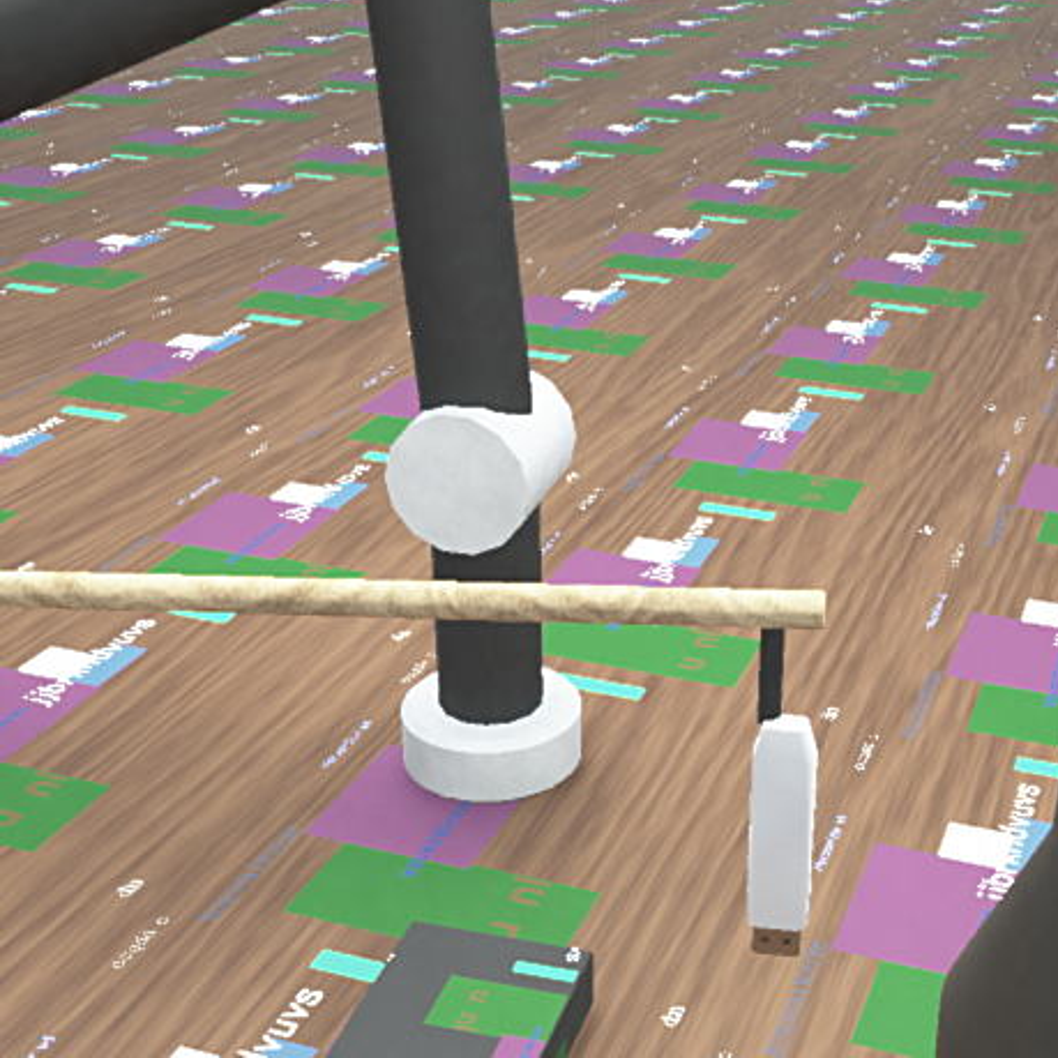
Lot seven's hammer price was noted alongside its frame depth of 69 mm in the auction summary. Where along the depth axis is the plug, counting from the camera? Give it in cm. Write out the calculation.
Physical span: about 1.0 cm
Opposite edges: (750, 833), (812, 837)
Span in pixels = sqrt((812 - 750)^2 + (837 - 833)^2) = 62 px
Focal length: about 1710 px
Depth = focal length * physical span / span in pixels = 1710 * 1.0 / 62 = 27.6 cm
